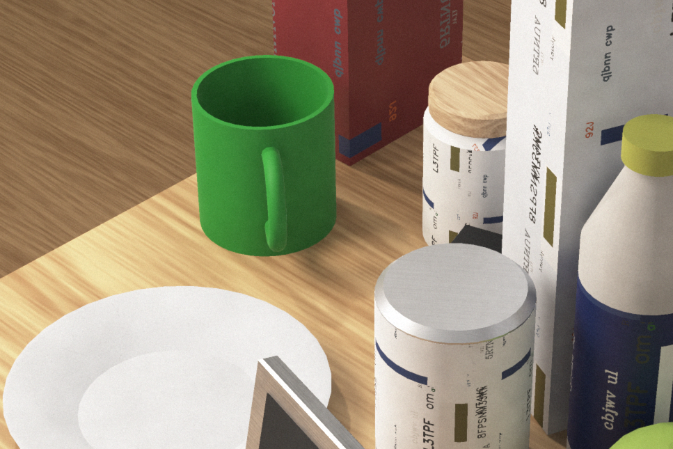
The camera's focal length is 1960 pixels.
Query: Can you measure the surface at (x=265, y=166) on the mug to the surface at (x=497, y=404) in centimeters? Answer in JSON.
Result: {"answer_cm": 22}
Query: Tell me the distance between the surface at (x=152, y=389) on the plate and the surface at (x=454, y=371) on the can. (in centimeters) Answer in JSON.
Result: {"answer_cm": 19.4}
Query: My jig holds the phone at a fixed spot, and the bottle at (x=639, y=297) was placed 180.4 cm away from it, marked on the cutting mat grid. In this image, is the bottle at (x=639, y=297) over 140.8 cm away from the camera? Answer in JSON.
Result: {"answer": true}
